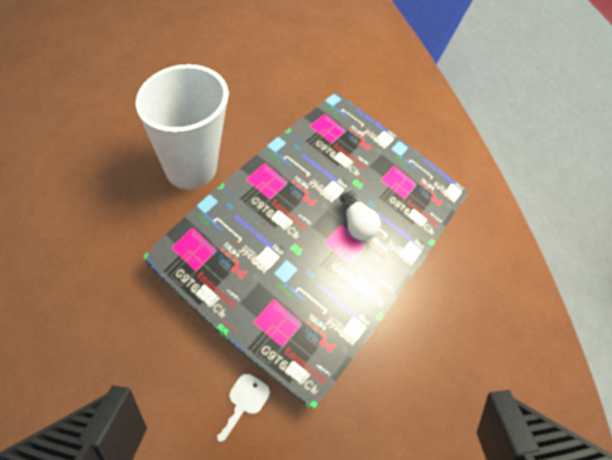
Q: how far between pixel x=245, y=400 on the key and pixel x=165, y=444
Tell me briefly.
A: They're about 7.1cm apart.
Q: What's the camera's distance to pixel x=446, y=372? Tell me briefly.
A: 29.8cm from the camera.
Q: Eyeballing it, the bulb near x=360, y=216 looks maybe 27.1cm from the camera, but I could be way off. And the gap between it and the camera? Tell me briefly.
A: Its depth is about 29.5cm.
